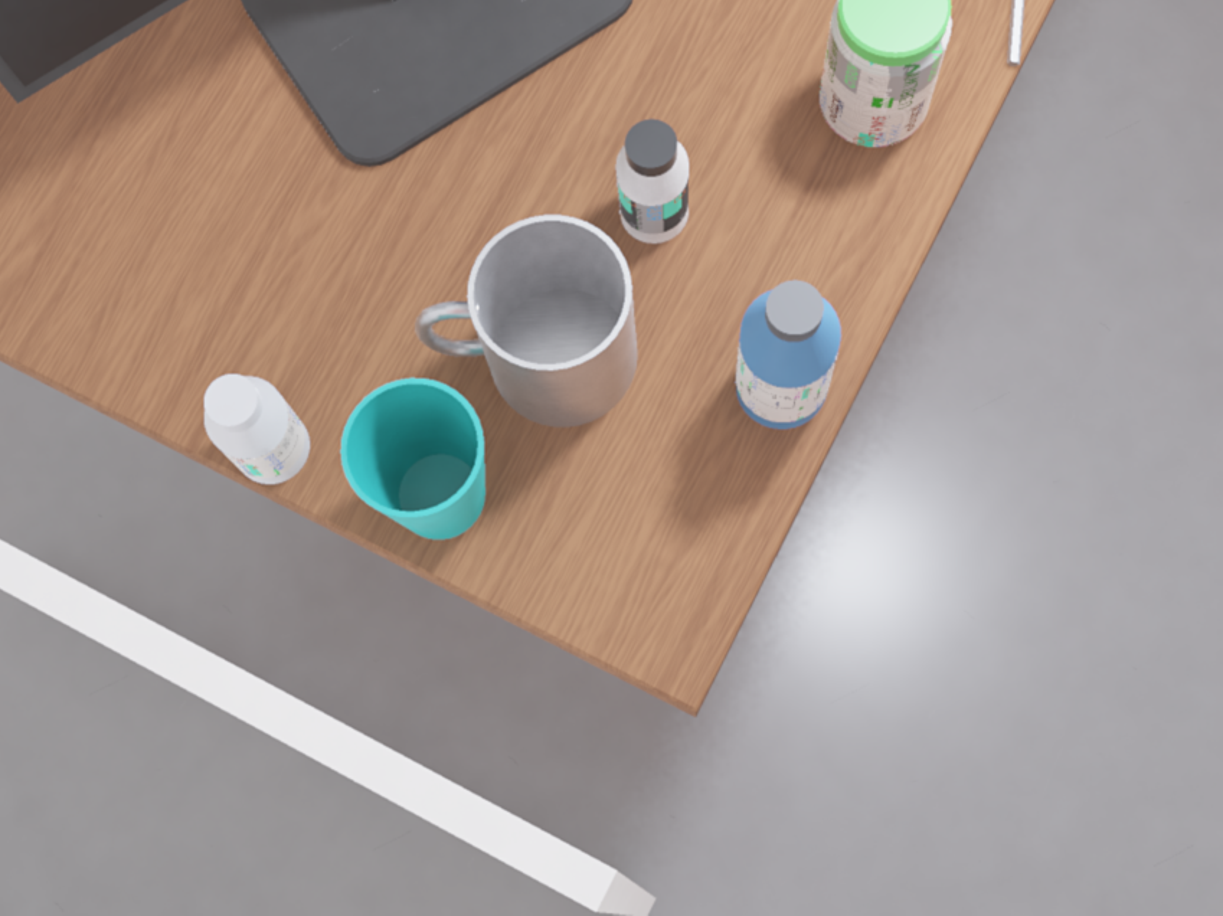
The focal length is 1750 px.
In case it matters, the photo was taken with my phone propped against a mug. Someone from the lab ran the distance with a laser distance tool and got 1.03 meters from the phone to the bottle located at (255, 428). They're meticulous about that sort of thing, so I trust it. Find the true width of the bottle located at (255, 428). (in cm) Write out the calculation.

Depth ≈ 103.0 cm (given)
Opposite edges: (226, 455), (282, 399)
Apparent size = √((282 − 226)² + (455 − 399)²) = 79 px
Actual size = depth × apparent size / focal length = 103.0 × 79 / 1750 = 4.6 cm
